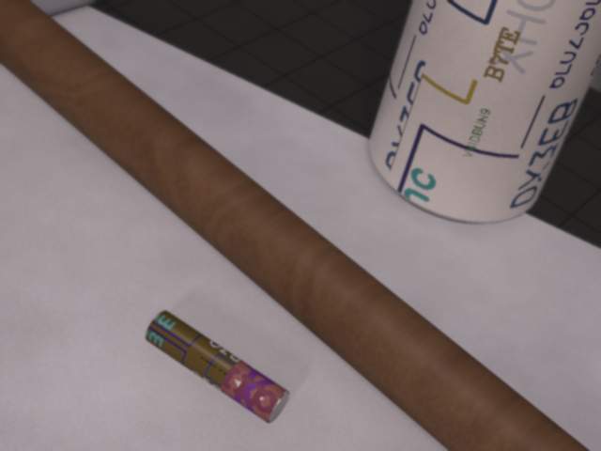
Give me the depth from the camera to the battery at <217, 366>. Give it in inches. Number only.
11.5
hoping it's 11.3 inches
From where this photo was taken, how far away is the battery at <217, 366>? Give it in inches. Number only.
11.5
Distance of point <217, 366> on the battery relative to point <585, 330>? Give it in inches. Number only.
5.1
